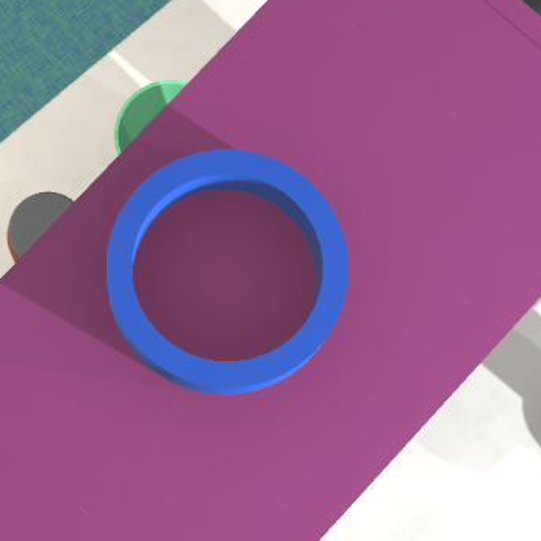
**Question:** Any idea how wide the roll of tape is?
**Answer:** 9.5 cm

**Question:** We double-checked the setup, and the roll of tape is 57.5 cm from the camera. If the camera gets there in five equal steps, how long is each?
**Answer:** 11.5 cm

